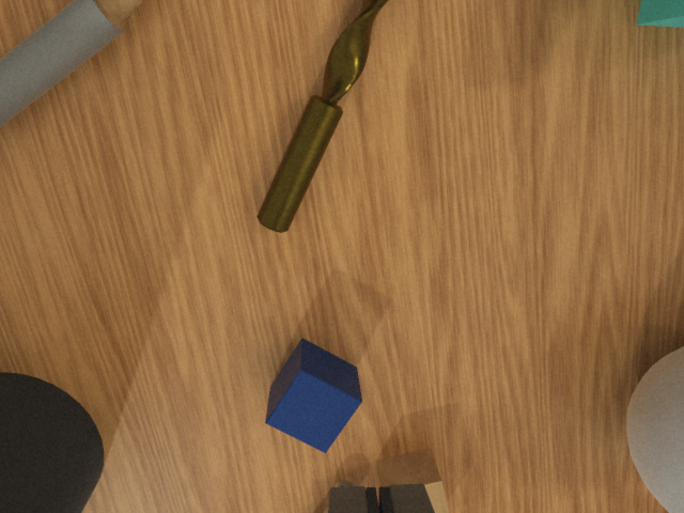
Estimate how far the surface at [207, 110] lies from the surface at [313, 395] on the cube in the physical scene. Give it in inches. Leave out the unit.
3.9
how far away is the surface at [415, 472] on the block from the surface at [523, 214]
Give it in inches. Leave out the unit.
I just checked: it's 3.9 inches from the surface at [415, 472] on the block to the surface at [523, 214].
3.9
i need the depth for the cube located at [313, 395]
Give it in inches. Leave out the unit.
6.8
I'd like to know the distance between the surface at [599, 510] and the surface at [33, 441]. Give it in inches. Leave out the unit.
8.3
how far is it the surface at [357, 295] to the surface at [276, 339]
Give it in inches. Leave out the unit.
1.3
